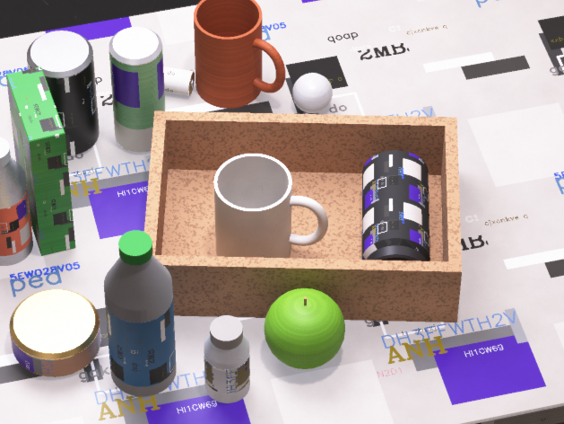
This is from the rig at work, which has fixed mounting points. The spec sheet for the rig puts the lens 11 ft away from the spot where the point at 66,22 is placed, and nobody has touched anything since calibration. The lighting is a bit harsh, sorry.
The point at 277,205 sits 7 ft from the camera.
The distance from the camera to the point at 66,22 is 11 ft.
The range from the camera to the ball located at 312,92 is 8 ft.
